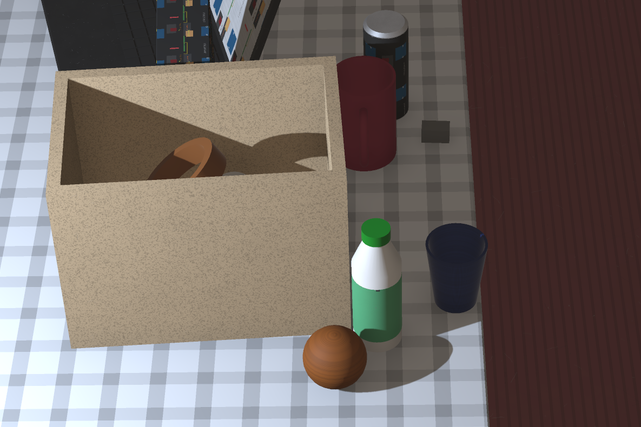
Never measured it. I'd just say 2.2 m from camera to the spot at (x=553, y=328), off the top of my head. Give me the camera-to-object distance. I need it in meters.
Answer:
approx. 2.97 m
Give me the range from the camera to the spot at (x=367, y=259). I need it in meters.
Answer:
approx. 2.02 m
